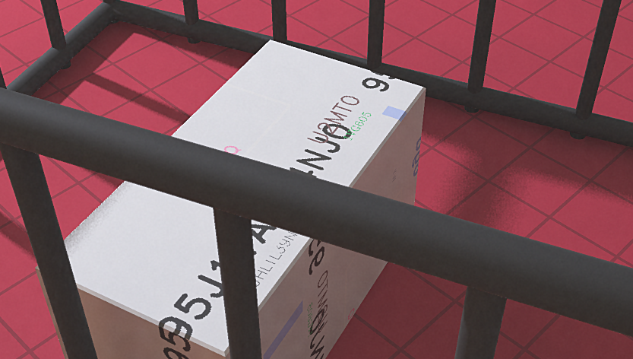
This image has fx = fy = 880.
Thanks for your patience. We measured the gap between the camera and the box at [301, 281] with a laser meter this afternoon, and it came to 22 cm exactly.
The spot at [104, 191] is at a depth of 32 cm.
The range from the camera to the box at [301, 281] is 22 cm.
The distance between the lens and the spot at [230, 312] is 15 cm.
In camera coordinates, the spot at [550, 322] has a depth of 27 cm.
